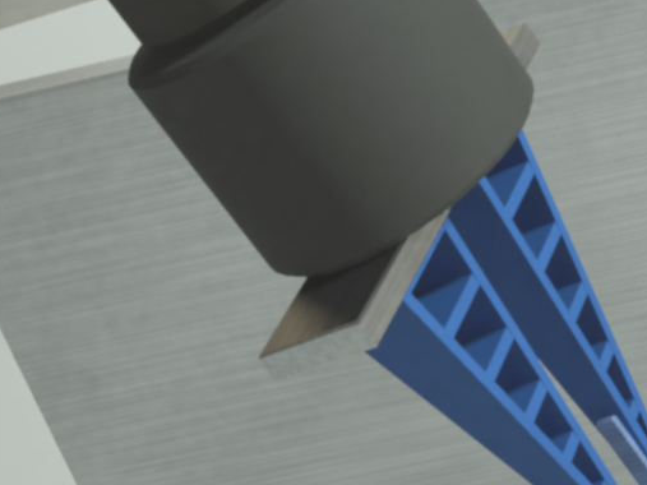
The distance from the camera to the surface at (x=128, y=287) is 499mm.
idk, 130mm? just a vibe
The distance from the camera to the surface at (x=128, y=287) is 499mm.
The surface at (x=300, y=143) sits 315mm from the camera.
